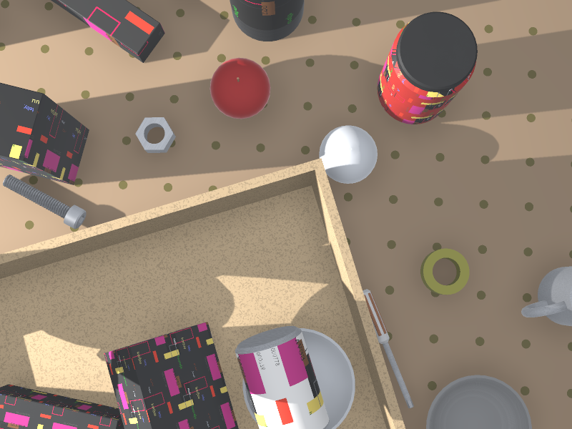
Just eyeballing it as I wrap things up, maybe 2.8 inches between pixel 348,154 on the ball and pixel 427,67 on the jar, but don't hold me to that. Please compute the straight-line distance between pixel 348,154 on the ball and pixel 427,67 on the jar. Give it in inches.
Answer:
~5.3 inches
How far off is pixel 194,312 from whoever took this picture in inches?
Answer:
I'd estimate 34.3 inches.
